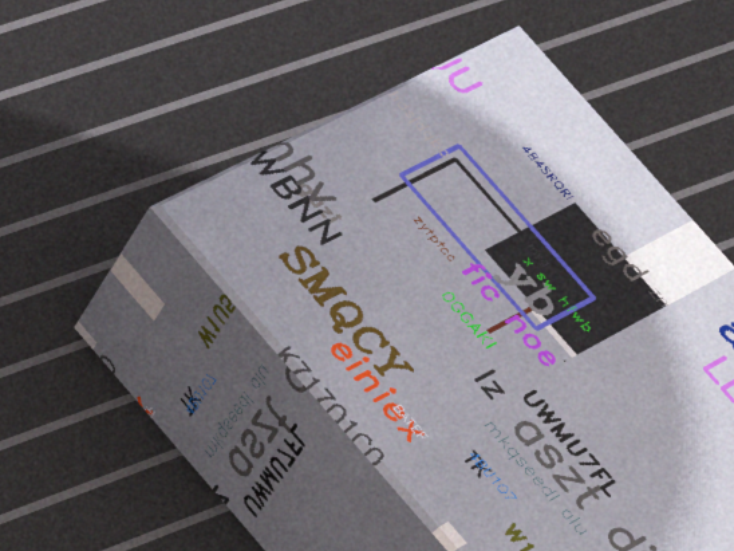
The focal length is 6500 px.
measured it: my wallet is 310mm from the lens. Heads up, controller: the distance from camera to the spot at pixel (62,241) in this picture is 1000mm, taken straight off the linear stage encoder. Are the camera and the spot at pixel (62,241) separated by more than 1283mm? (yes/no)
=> No.
